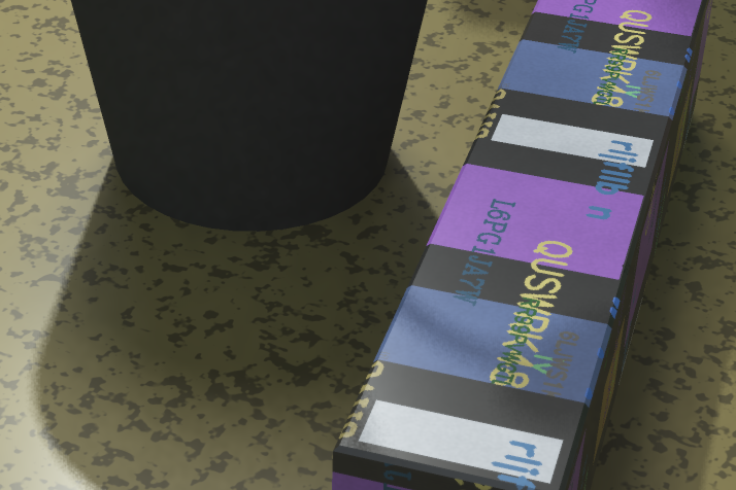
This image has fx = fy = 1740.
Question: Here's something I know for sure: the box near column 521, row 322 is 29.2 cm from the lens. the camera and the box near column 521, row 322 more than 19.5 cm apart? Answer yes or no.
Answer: yes

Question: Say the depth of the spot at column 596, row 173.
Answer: That's 33 cm.

